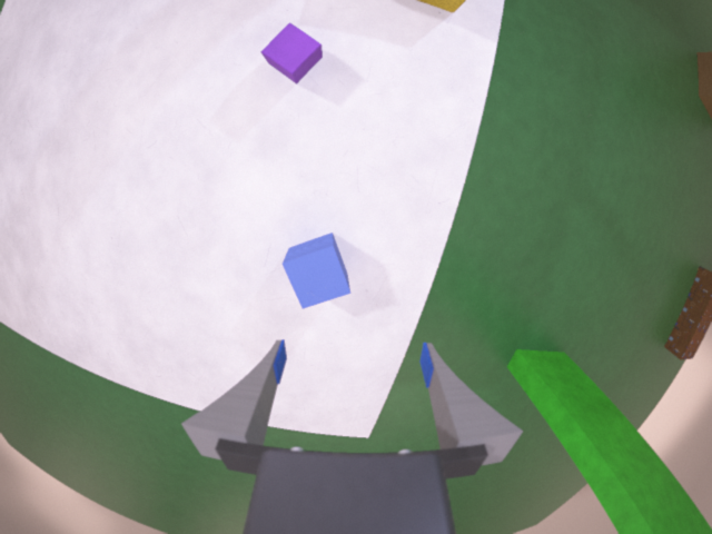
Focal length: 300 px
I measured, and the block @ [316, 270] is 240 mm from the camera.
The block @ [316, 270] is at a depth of 240 mm.
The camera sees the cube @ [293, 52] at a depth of 184 mm.
